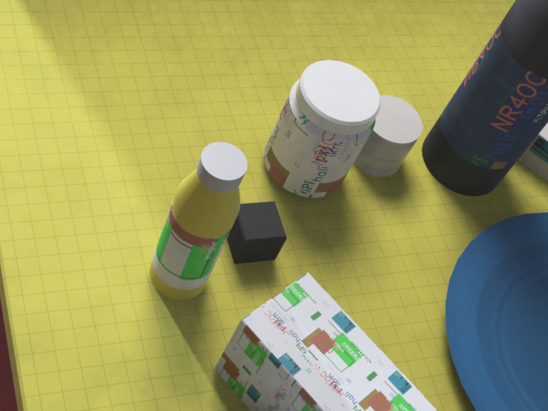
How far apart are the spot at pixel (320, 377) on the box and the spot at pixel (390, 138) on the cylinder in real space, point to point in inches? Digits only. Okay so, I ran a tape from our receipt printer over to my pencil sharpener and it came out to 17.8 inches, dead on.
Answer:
9.9
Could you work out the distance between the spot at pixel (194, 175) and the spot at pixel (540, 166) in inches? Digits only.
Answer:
15.3
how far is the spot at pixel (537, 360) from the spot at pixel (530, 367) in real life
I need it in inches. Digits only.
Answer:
0.4
